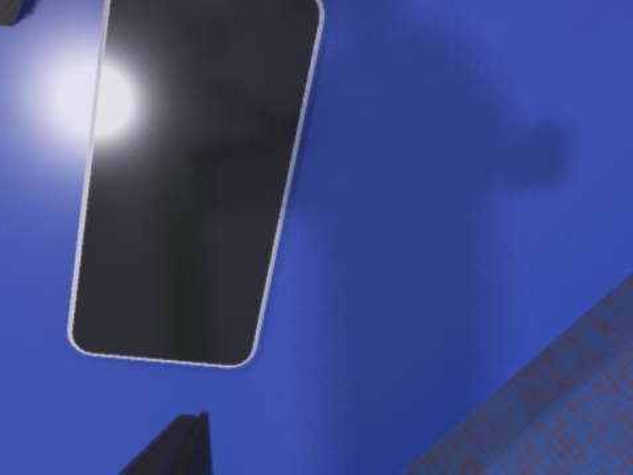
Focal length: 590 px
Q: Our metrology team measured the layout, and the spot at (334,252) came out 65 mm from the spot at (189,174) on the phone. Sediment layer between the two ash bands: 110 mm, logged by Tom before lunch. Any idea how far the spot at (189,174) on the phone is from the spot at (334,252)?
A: 65 mm
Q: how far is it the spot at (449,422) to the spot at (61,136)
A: approx. 204 mm
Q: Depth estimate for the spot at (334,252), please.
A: approx. 237 mm
